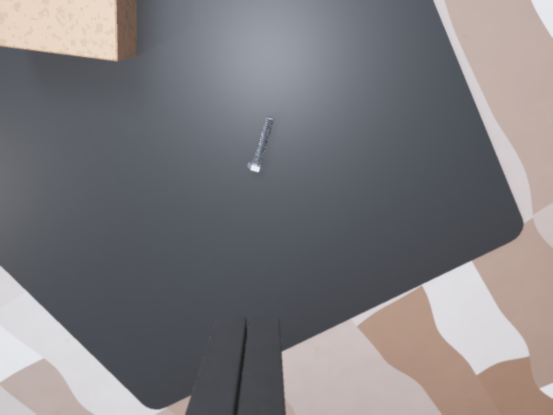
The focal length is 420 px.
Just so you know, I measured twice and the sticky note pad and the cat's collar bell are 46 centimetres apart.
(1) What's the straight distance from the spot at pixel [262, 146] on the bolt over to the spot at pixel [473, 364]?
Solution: 27 centimetres
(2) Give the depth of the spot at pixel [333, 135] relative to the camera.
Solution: 28.4 centimetres
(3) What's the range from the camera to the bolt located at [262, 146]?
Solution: 28 centimetres
